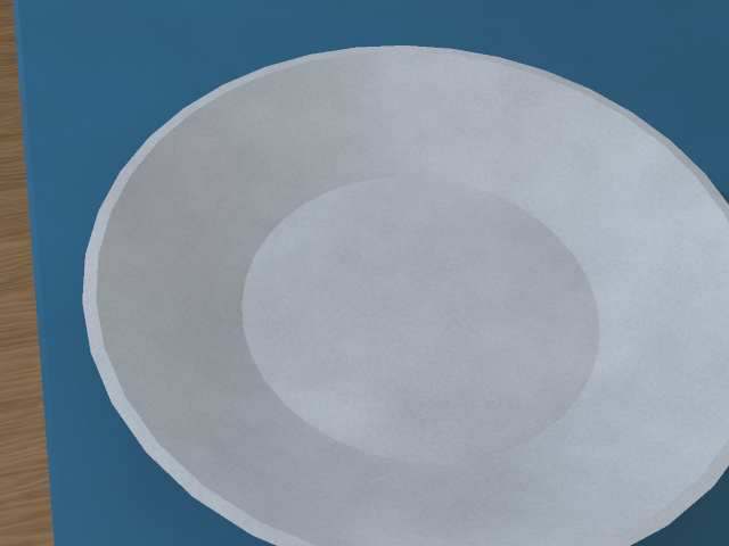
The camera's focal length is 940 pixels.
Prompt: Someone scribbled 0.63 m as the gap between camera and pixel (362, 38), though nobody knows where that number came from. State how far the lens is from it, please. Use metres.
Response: 0.318 m

